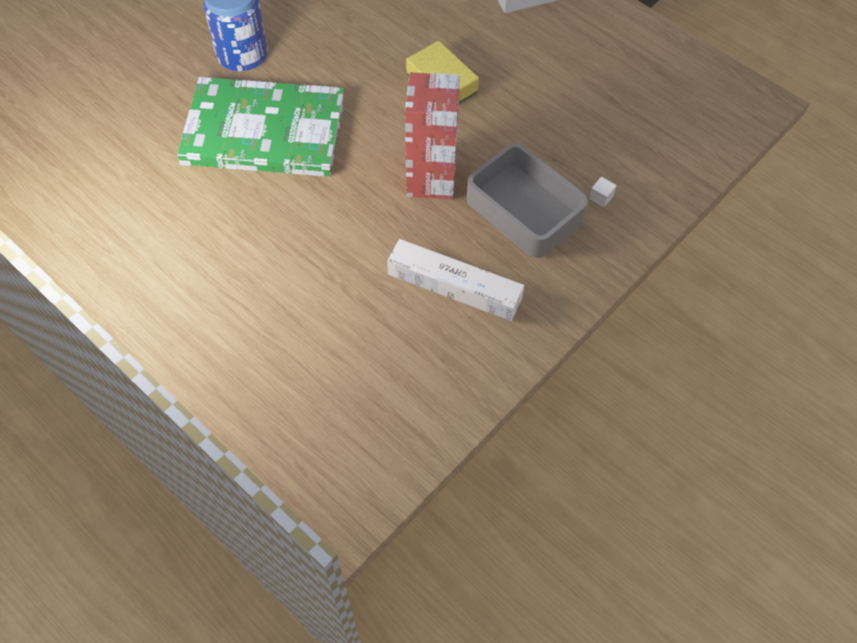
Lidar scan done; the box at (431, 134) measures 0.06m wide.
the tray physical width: 0.14m
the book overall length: 0.2m
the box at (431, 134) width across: 0.06m
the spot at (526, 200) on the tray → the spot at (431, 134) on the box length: 0.17m
